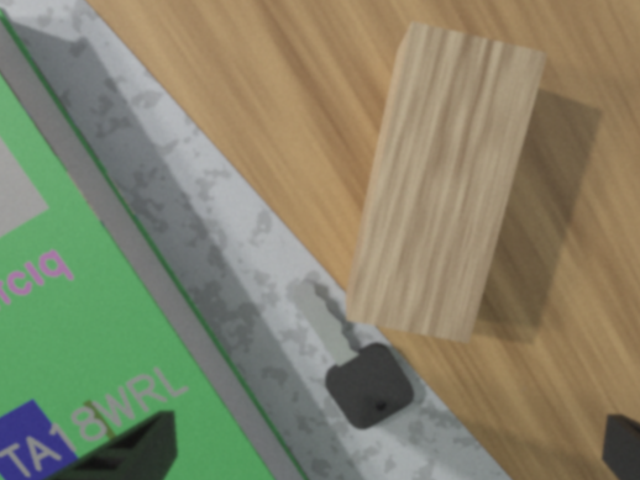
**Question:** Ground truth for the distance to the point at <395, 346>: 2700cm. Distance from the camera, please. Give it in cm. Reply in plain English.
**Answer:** It looks closer to 12.7cm, so I'd double-check that 2700cm.

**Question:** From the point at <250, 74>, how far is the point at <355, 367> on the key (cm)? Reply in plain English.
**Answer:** I'd say 9.7cm.

